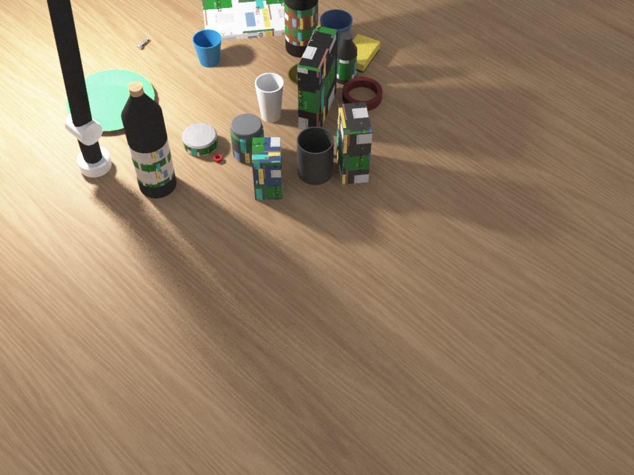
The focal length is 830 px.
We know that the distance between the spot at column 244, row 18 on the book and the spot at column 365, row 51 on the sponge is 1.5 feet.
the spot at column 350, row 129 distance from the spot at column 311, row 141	0.6 feet
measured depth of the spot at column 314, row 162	7.9 feet
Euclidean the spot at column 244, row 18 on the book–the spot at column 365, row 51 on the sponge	1.5 feet
